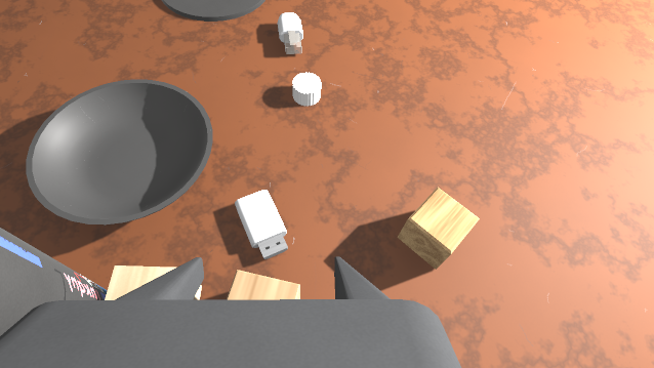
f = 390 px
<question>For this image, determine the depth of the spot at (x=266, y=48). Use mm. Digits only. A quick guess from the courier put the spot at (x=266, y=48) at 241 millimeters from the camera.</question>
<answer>291</answer>
